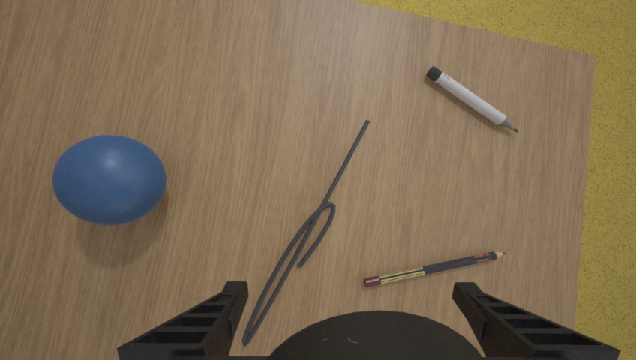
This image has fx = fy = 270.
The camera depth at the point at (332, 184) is 239 millimeters.
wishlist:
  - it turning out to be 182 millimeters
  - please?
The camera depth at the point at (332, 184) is 239 millimeters.
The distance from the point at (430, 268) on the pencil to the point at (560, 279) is 137 millimeters.
